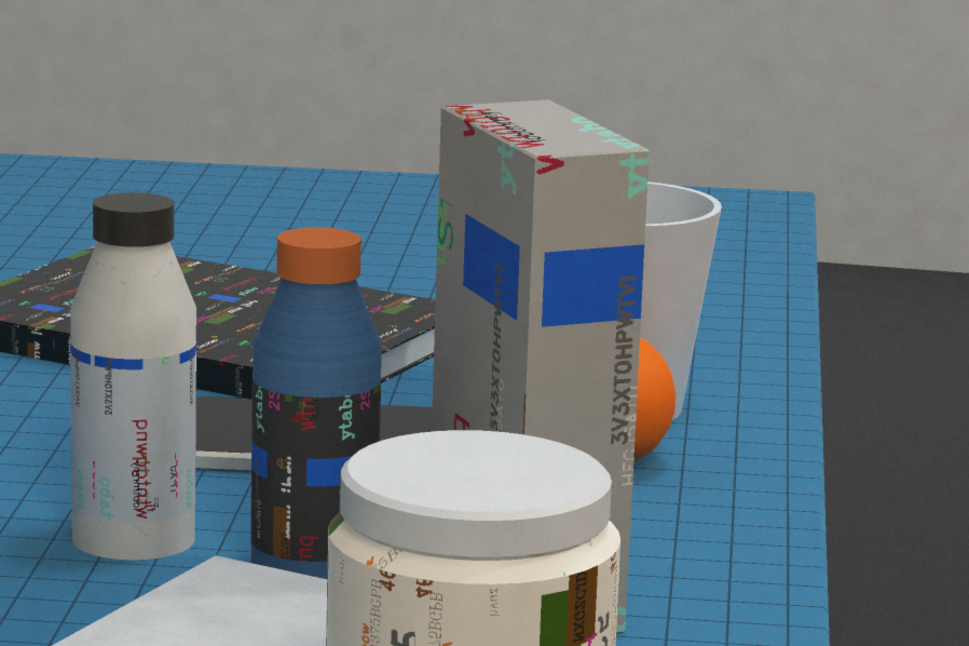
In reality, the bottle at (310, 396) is 4.6 cm wide.
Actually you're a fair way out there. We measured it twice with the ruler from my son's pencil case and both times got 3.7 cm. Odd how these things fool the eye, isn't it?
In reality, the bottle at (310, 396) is 3.7 cm wide.
